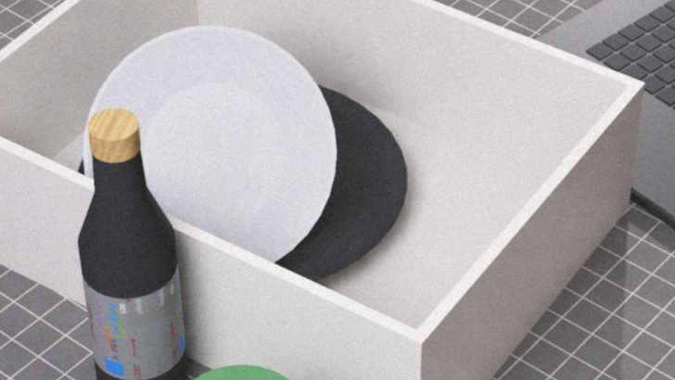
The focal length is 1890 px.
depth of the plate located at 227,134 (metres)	1.341
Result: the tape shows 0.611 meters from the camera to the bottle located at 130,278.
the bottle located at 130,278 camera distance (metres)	0.611
